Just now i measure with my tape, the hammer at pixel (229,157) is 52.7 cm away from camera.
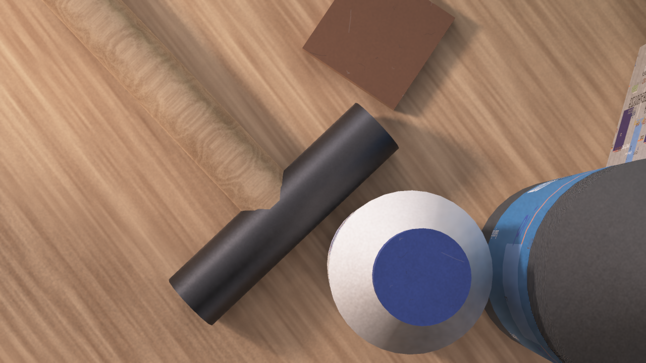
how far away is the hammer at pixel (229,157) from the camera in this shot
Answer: 52.7 cm.
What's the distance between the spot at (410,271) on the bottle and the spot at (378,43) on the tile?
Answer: Roughly 18.1 cm.
